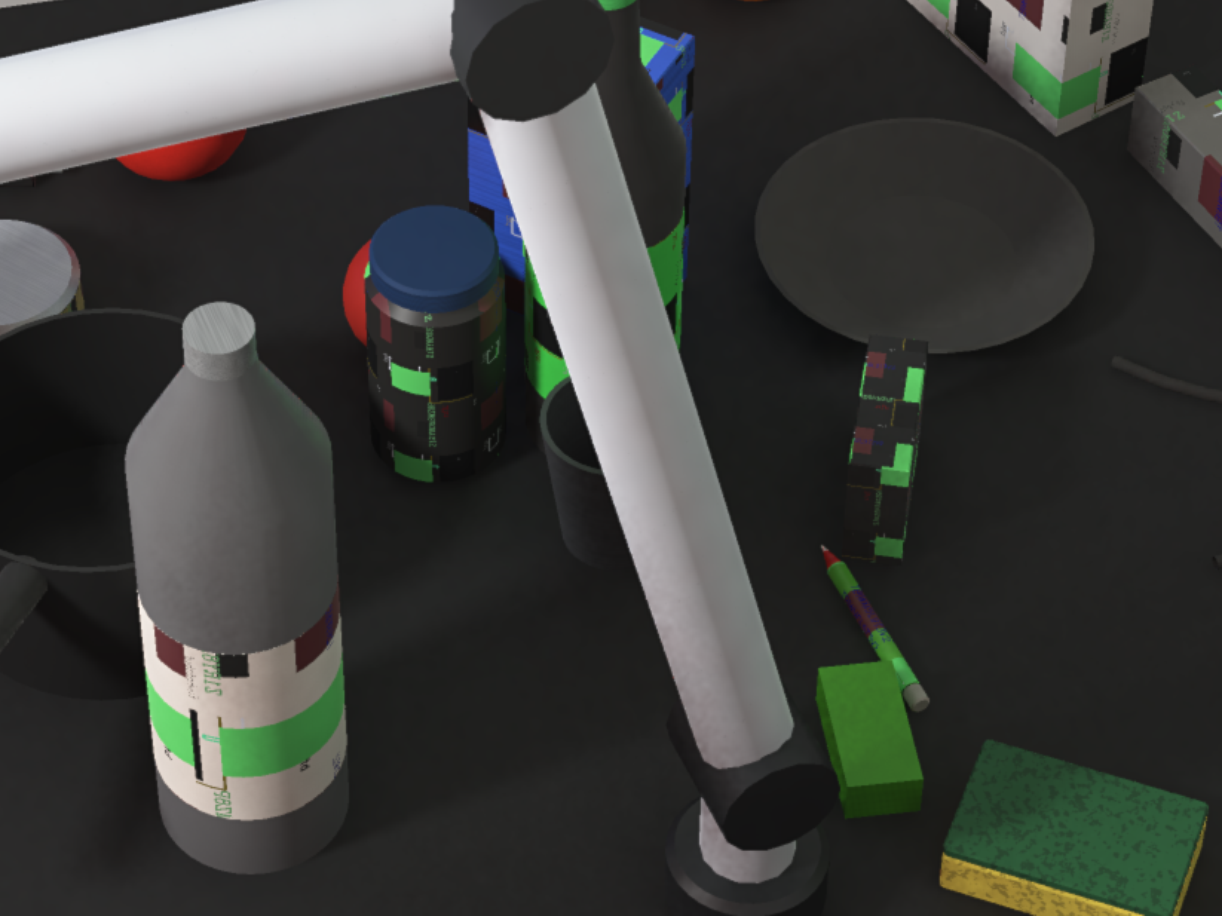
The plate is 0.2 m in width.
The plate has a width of 0.2 m.
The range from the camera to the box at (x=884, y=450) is 2.34 m.
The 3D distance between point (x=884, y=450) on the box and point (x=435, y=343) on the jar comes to 0.25 m.
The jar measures 0.08 m across.
